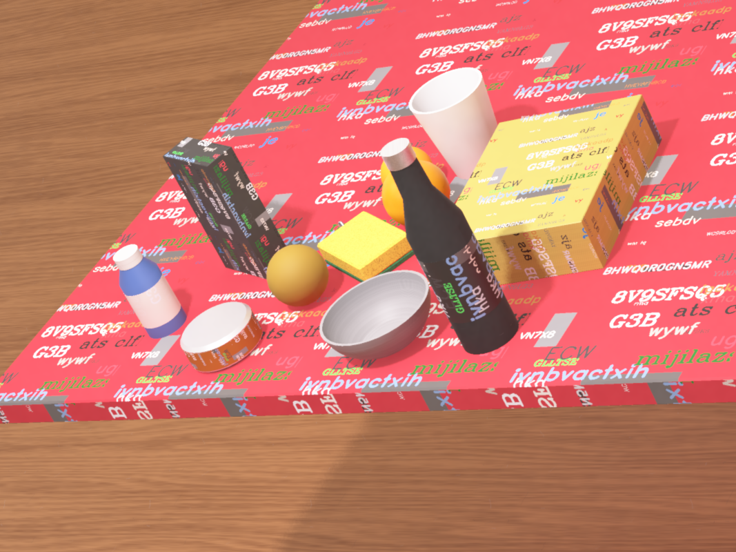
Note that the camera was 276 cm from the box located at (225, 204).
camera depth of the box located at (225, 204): 276 cm
